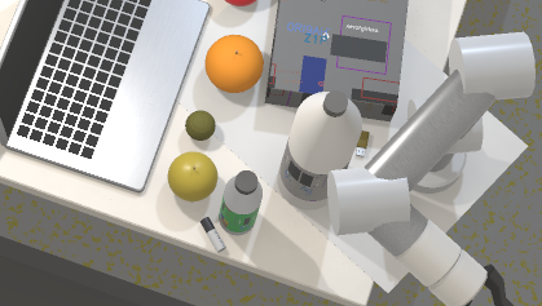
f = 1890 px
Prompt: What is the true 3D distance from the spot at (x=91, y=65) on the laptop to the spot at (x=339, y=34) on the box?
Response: My estimate is 0.35 meters.

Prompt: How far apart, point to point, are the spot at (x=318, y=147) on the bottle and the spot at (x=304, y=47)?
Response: That's roughly 0.28 meters.

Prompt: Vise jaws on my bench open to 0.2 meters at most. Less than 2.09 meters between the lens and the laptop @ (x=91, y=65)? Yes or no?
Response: no

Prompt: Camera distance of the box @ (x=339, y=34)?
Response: I'd say 2.67 meters.

